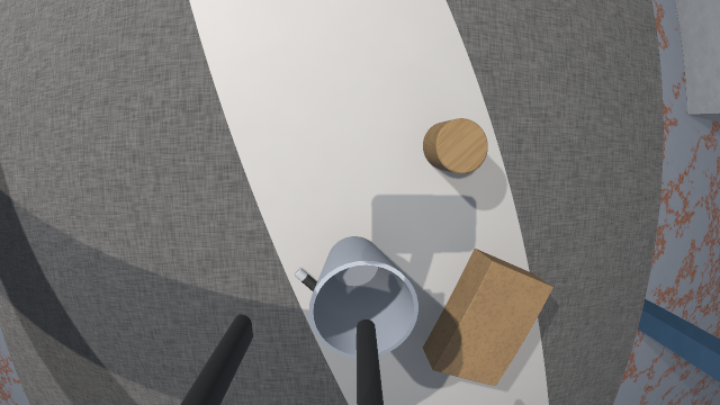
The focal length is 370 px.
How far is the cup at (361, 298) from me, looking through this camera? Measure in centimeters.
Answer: 32.2 cm
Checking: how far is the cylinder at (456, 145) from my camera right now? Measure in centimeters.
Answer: 29.1 cm
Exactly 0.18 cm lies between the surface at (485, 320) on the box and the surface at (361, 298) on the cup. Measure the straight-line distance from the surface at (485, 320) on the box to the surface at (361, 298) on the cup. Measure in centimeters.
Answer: Roughly 11.9 cm. The 0.18 cm figure must have the wrong number or unit.
